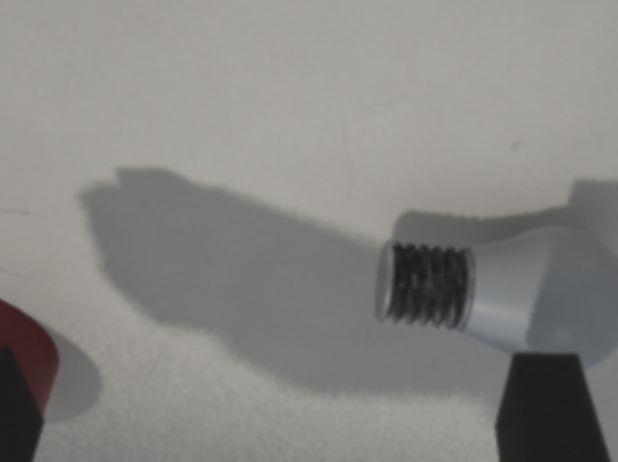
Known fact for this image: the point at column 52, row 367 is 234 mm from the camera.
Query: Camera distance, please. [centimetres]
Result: Depth: 23.4 cm.
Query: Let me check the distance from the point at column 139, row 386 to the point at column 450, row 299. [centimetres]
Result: 11 cm
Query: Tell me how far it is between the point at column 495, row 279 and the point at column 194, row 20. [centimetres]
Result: Straight line: 7.8 cm.
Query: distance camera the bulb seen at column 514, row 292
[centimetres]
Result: The camera is 17.2 cm from the bulb seen at column 514, row 292.
